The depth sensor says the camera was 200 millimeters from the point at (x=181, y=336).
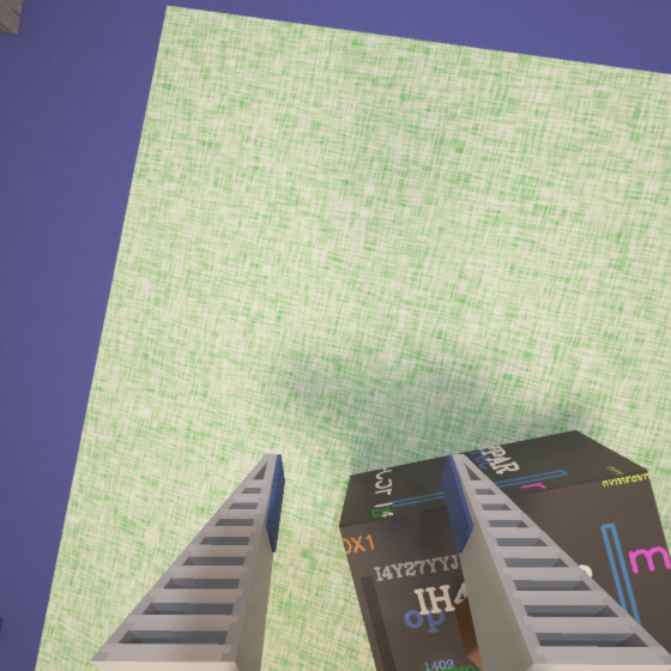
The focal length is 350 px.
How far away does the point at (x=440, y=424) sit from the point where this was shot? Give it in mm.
182
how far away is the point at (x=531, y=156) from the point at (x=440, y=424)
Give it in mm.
140
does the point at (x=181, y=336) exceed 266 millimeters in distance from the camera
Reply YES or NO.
NO
